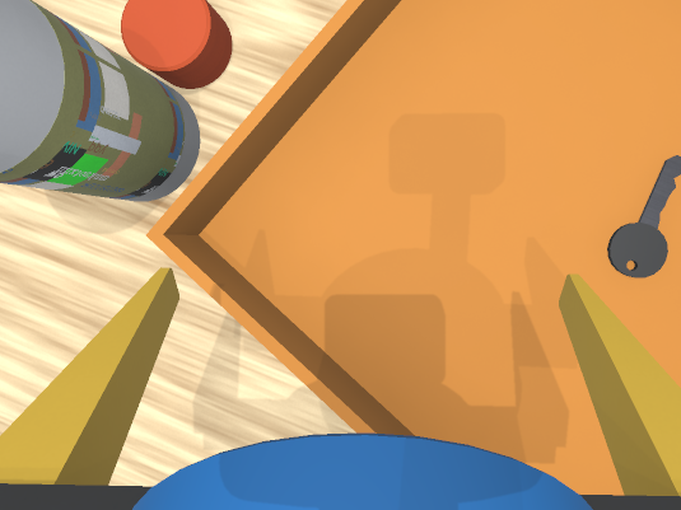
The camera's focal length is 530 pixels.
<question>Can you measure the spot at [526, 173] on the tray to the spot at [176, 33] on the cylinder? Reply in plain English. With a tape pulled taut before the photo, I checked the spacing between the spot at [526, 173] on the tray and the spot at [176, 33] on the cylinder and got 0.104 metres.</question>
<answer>No need to estimate: it's 0.104 metres.</answer>
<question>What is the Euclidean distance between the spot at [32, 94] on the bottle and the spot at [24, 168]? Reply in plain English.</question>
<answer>Straight line: 0.018 metres.</answer>
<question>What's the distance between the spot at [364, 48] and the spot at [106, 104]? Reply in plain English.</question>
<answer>0.074 metres</answer>
